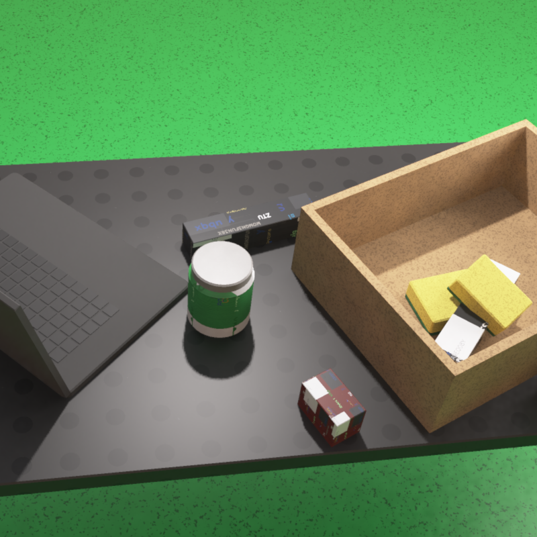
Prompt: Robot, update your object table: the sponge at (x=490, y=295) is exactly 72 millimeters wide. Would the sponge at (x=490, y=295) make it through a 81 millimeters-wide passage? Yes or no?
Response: yes

